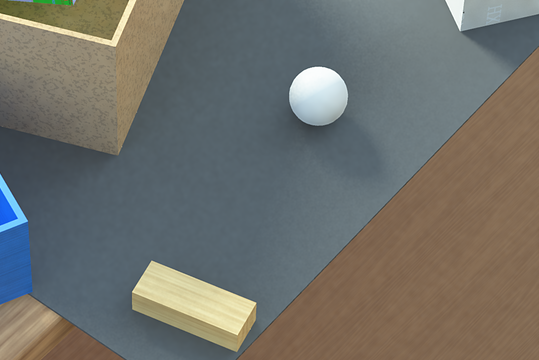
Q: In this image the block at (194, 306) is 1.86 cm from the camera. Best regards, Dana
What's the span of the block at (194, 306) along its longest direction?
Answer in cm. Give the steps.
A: 1.86 cm can't be right, so I'll go by the picture.
Depth ≈ 185.9 cm
Edge pixels: (137, 282), (250, 328)
Apparent span = √((250 - 137)² + (328 - 282)²) = 122 px
Focal length ≈ 2700 px
Real span = depth × apparent span / focal length = 185.9 × 122 / 2700 = 8.4 cm
